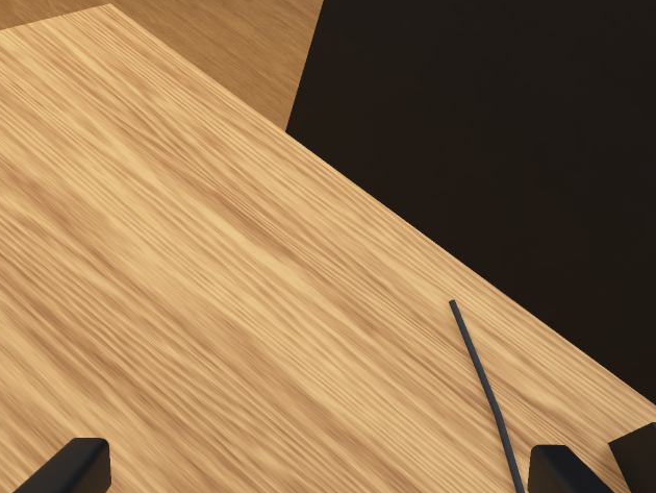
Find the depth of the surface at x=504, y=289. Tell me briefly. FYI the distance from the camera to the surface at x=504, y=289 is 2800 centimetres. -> Roughly 72.9 centimetres. The 2800 centimetres figure must have the wrong number or unit.
